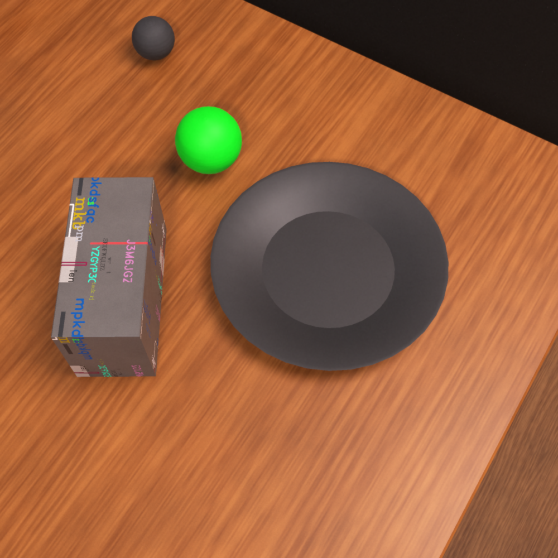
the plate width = 18.8 cm
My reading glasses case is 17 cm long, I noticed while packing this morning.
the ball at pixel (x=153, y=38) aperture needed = 3.9 cm
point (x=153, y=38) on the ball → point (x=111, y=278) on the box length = 27.3 cm
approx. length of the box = 15 cm
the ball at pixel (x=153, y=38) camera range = 71.7 cm
